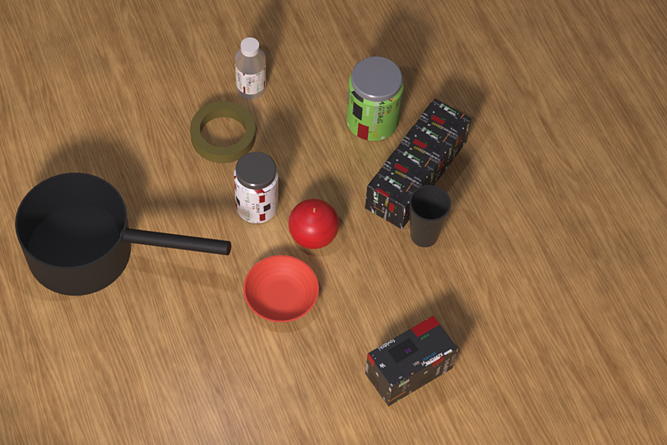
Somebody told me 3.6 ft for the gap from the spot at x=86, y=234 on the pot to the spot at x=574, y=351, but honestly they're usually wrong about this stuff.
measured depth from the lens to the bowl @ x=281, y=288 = 7.2 ft
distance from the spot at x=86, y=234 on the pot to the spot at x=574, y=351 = 2.6 ft
